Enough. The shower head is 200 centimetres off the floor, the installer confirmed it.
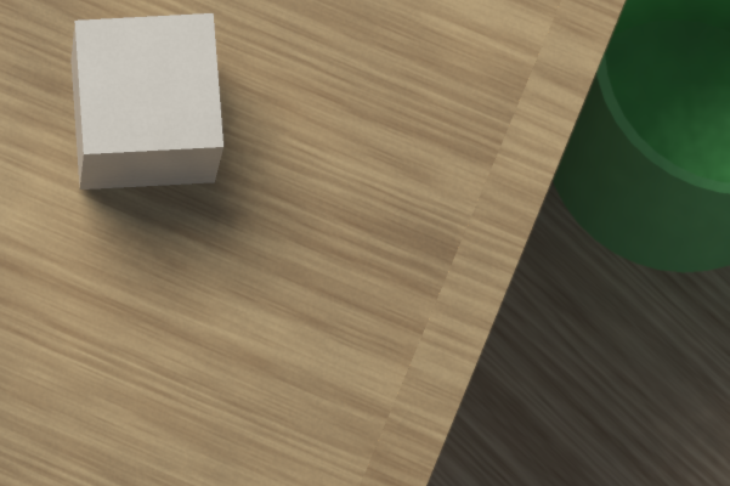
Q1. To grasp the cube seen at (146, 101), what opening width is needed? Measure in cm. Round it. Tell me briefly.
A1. In reality, the cube seen at (146, 101) is 3 centimetres wide.

